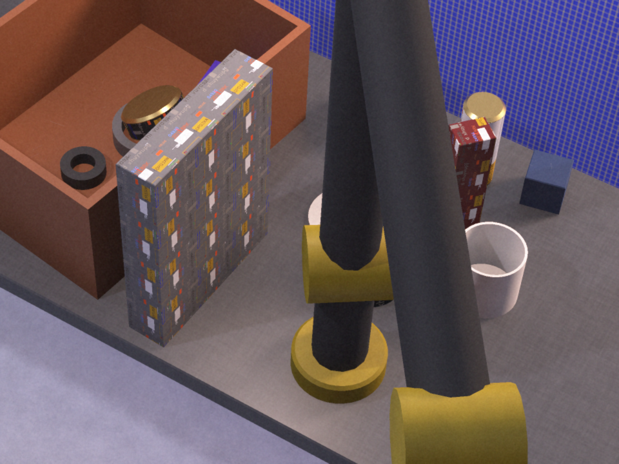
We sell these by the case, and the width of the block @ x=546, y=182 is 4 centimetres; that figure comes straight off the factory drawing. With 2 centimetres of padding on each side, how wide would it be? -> That comes to 8 centimetres.
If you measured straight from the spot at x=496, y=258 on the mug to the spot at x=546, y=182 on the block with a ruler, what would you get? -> A straight line from the spot at x=496, y=258 on the mug to the spot at x=546, y=182 on the block would be 9 centimetres long.
